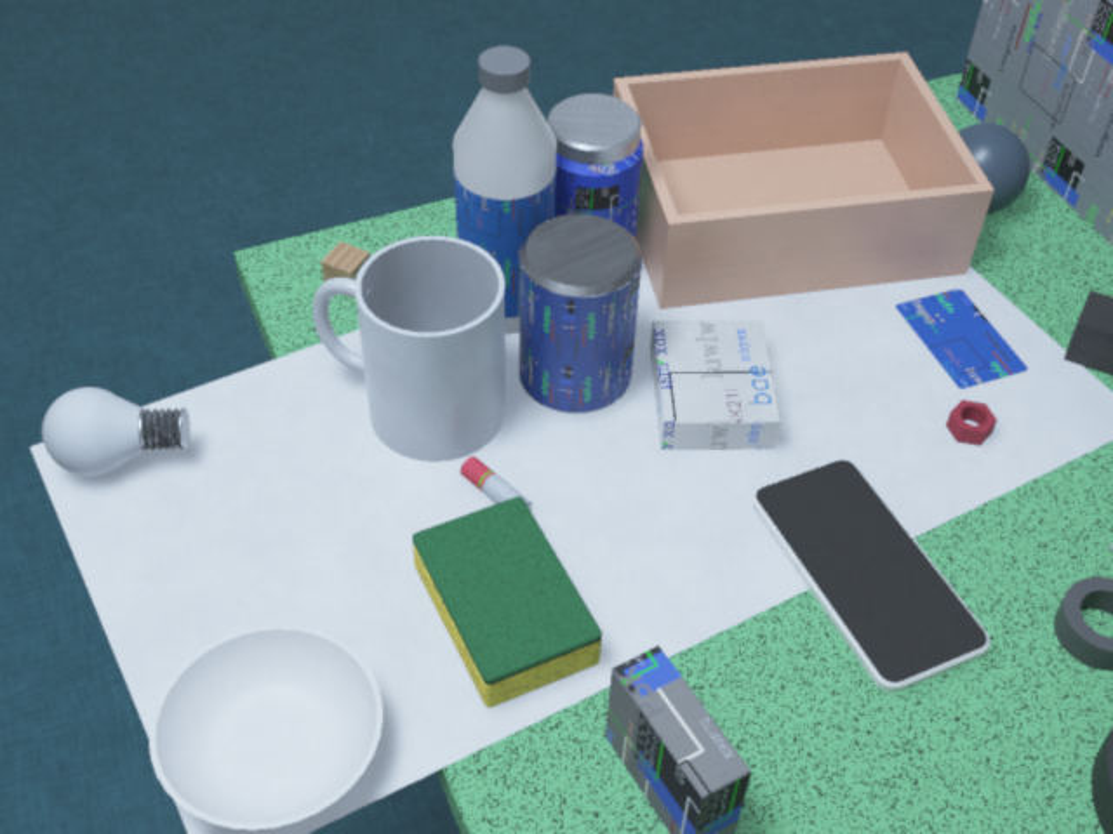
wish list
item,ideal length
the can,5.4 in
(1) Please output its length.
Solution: 4.9 in
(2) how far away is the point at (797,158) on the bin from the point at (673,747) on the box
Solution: 22.2 in
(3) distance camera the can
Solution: 32 in
